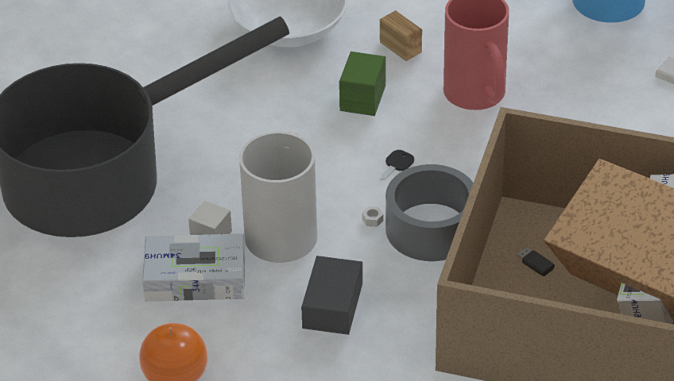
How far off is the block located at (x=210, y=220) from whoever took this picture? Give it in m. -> About 2.19 m from the camera.
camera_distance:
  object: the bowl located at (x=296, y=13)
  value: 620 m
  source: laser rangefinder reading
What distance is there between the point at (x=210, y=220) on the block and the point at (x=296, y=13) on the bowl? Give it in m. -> I'd say 0.38 m.
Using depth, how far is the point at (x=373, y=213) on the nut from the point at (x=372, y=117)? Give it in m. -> My estimate is 0.16 m.
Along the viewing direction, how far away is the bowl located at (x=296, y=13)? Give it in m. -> Roughly 2.47 m. The 620 m figure must have the wrong number or unit.
